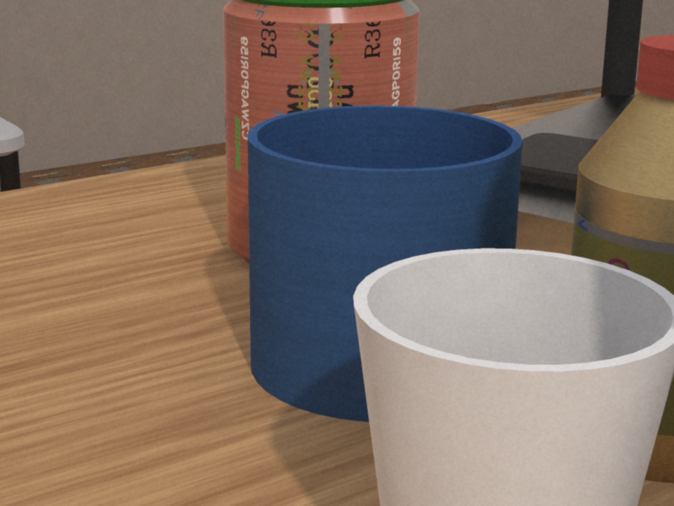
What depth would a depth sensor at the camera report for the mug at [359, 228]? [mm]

around 364 mm

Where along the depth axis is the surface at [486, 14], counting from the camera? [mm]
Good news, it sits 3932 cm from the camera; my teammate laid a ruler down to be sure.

That 3932 cm doesn't fit this picture. I'd estimate 3932 mm.

